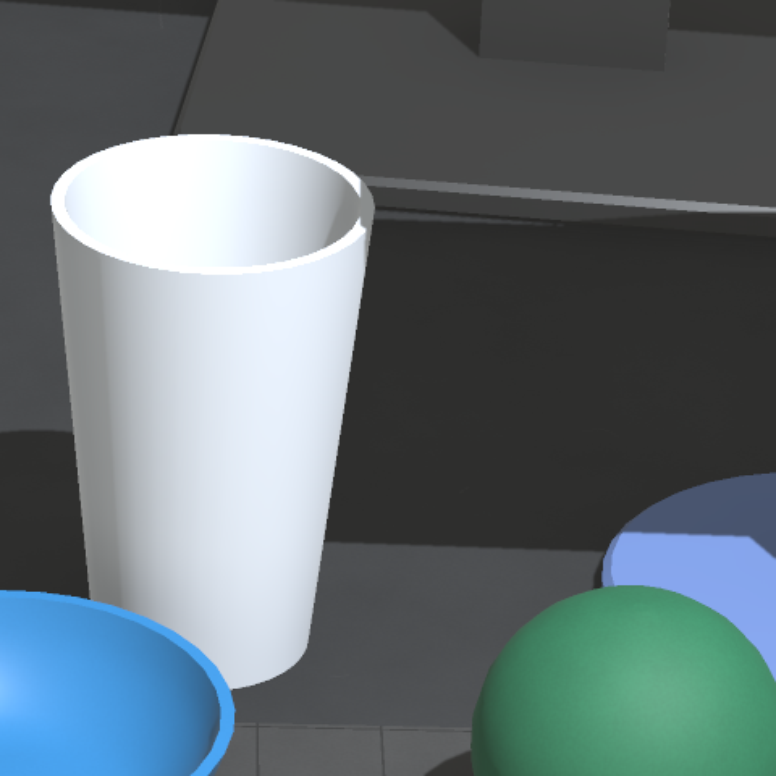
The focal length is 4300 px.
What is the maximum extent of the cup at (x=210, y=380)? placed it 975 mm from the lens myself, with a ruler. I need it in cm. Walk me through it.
Depth = 97.5 cm (from the question)
Endpoints: (148, 618), (223, 135)
Size in pixels = sqrt((223 - 148)**2 + (618 - 135)**2) = 489 px
Physical size = depth * size in pixels / focal length = 97.5 * 489 / 4300 = 11.1 cm
